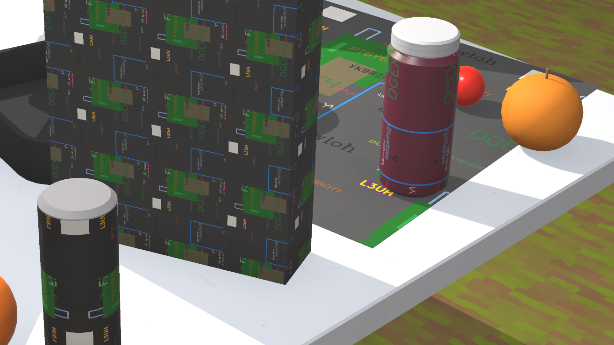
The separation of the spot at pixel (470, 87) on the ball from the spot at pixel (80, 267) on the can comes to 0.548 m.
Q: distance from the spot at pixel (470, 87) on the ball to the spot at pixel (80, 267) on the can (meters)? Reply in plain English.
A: The straight-line distance between the spot at pixel (470, 87) on the ball and the spot at pixel (80, 267) on the can is 0.548 m.
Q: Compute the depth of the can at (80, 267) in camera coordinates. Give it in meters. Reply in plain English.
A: The distance from the camera to the can at (80, 267) is 0.954 m.
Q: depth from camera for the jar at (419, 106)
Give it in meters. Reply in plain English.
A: The scene depth at the jar at (419, 106) is 1.197 m.
